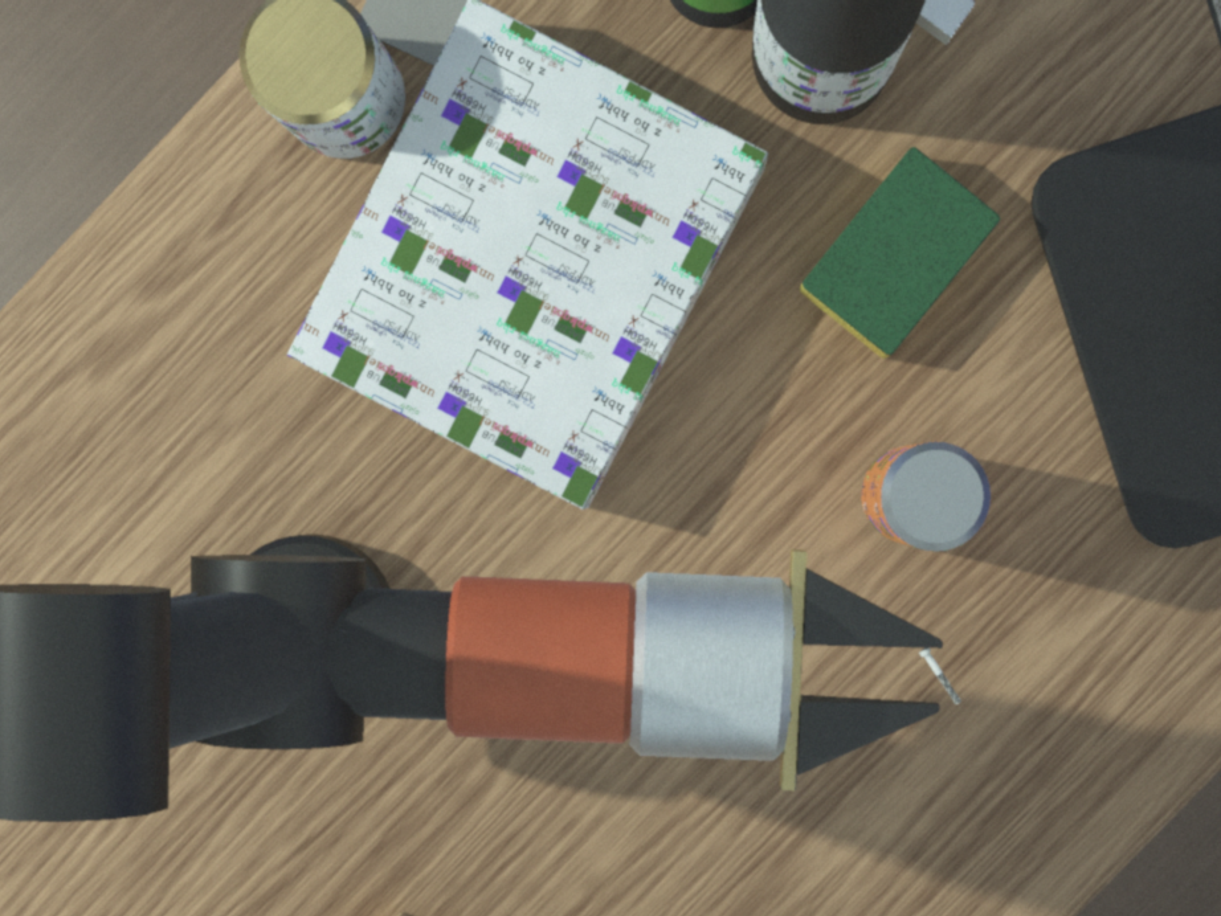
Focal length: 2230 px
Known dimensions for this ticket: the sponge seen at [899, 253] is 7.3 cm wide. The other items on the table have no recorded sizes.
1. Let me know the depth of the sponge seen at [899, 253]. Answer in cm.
142.7
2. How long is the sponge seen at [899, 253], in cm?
11.6
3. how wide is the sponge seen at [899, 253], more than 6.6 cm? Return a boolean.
true
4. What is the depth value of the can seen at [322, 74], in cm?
131.7
